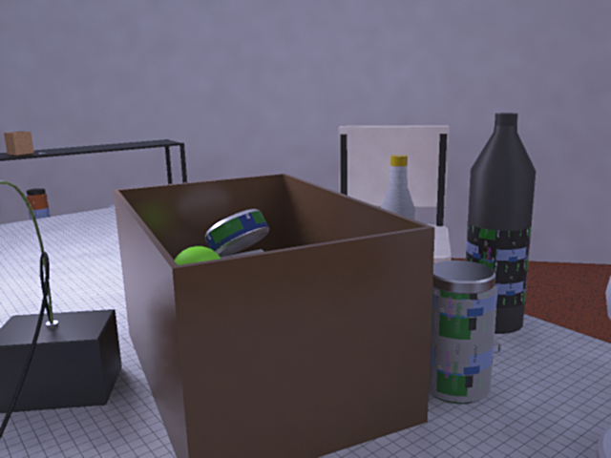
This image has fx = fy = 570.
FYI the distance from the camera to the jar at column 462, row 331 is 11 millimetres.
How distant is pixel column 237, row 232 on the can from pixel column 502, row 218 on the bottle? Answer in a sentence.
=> That's roughly 362 millimetres.
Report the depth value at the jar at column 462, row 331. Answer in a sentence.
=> I think there's been a mix-up: it looks like 624 millimetres, not 11 millimetres.
